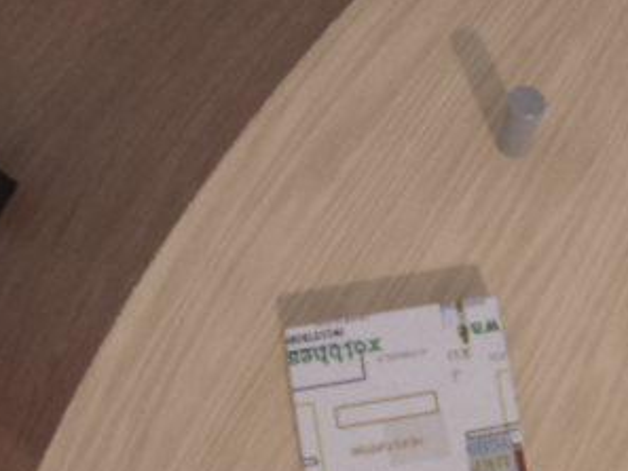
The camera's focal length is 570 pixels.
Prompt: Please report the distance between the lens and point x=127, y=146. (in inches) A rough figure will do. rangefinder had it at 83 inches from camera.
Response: Depth: 83 inches.

